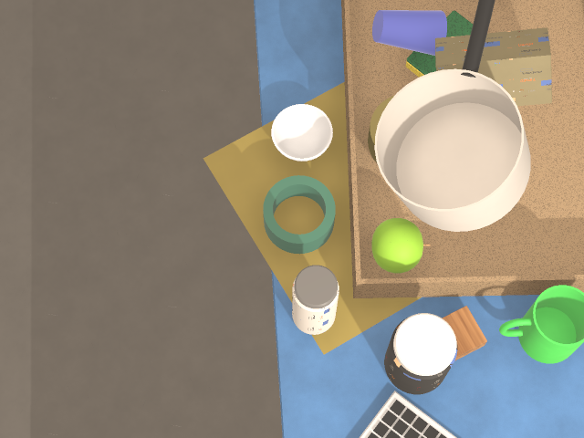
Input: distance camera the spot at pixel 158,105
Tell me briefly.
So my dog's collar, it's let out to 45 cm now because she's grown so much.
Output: Approximately 250 cm.
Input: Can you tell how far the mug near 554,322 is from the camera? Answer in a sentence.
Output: The mug near 554,322 sits about 167 cm away.
